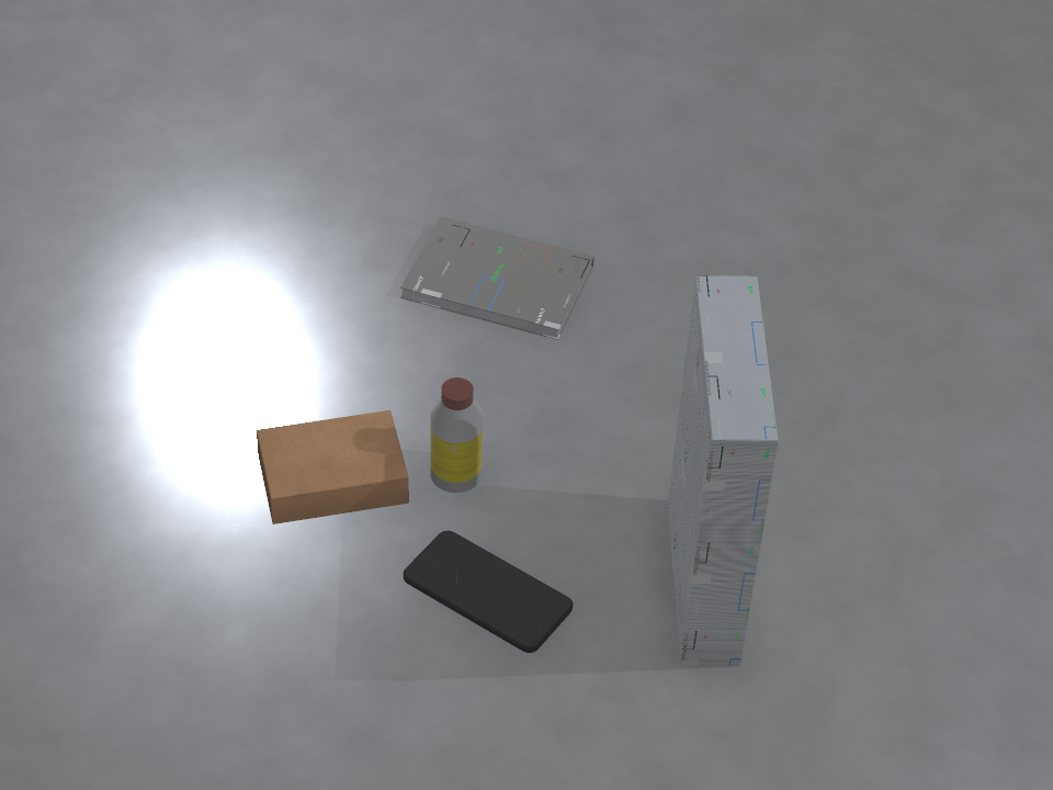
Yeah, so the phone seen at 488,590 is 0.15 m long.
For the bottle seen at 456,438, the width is 0.05 m.
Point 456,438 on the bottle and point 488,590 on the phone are 0.15 m apart.
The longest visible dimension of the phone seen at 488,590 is 0.15 m.
